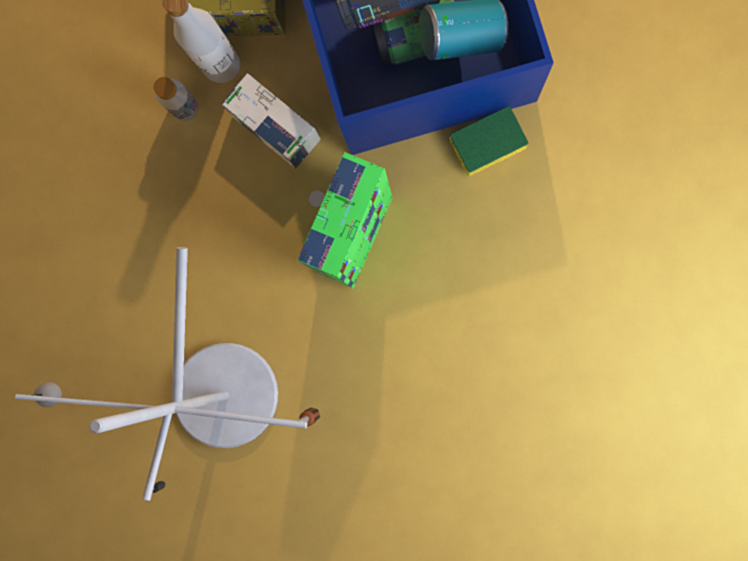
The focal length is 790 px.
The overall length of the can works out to 12.3 cm.
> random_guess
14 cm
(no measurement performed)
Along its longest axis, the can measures 12.3 cm.
